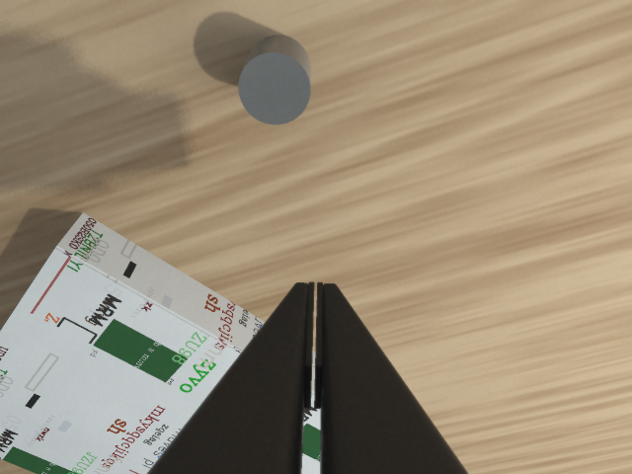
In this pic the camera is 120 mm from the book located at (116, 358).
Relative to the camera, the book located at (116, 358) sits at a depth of 120 mm.
